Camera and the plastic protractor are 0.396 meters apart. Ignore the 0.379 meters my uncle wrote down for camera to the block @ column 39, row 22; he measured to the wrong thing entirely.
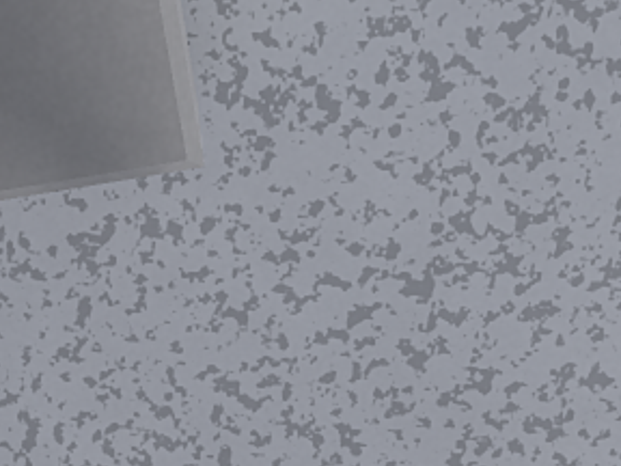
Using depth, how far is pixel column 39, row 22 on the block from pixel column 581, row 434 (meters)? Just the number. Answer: 0.084
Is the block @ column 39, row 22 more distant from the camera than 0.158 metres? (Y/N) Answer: N.
